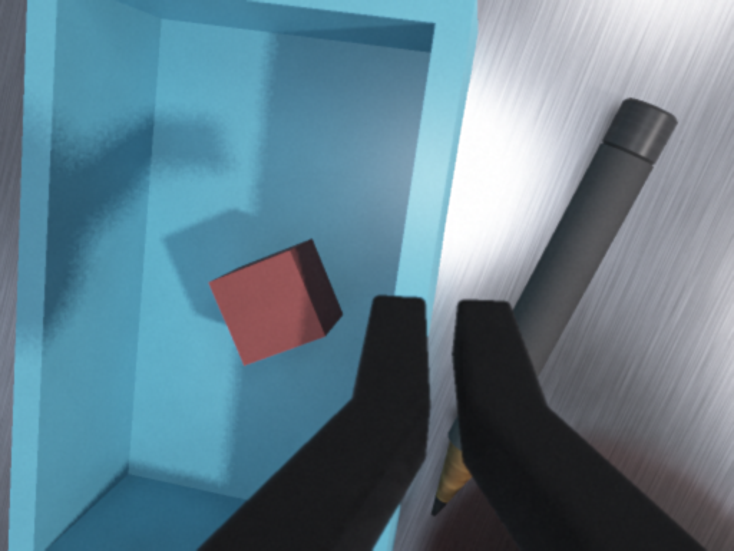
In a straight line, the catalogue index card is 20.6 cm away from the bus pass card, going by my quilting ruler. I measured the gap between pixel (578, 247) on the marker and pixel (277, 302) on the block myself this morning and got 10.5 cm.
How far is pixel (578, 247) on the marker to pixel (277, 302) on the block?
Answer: Measured point to point, pixel (578, 247) on the marker and pixel (277, 302) on the block are 10.5 cm apart.
